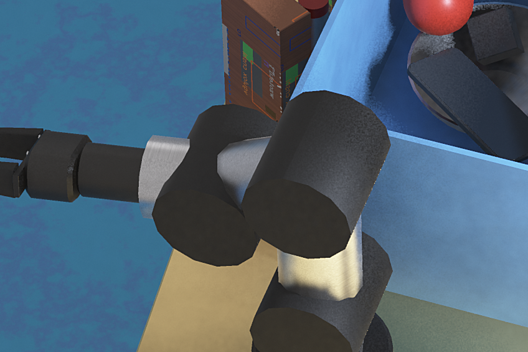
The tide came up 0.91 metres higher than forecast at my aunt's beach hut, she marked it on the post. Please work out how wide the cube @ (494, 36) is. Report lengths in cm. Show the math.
Distance from the camera ≈ 316.5 cm
Opposite edges: (472, 43), (517, 28)
Apparent span = √((517 - 472)² + (43 - 28)²) = 47 px
Focal length ≈ 3180 px
Real span = distance from the camera × apparent span / focal length = 316.5 × 47 / 3180 = 4.7 cm
